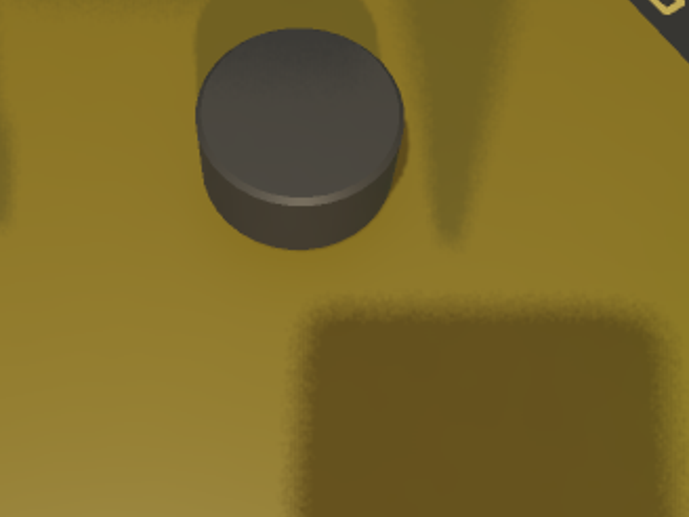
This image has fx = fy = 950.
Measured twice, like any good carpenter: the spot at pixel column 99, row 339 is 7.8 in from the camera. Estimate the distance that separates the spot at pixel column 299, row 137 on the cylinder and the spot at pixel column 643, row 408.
about 3.6 in
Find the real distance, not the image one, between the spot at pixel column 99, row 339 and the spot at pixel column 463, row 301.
about 3.1 in
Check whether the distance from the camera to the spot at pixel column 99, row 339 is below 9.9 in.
yes
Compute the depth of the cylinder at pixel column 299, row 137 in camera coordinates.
about 7.8 in
